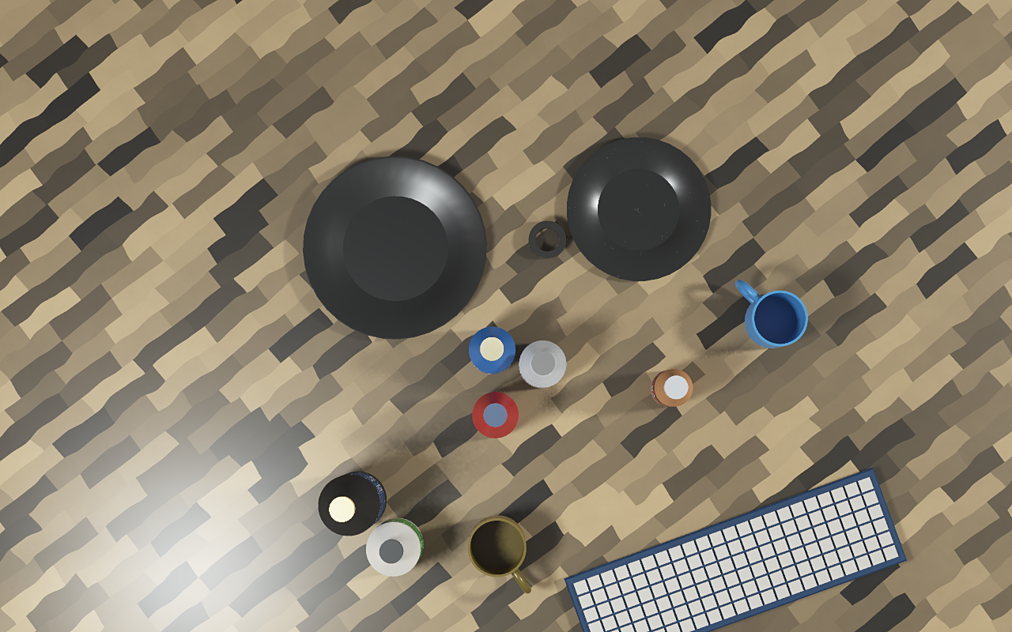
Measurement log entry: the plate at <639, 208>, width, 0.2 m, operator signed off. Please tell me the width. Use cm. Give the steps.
Physical size = 20.0 cm, as given
No estimate is needed, so the answer is 20.0 cm.
